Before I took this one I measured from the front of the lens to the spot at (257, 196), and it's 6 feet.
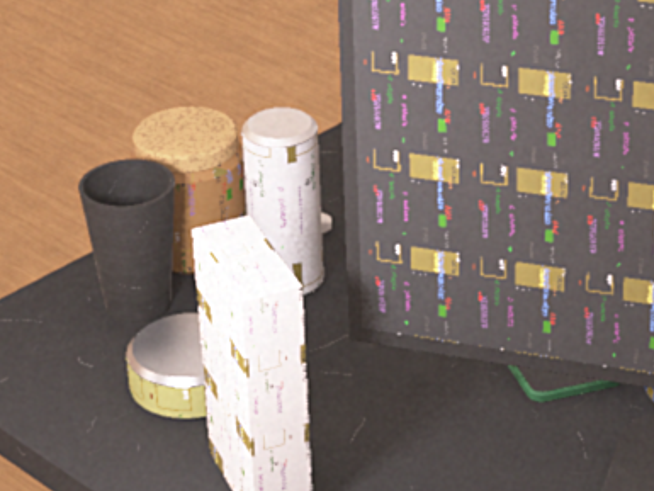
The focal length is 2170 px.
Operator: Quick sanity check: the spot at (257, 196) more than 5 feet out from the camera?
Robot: yes
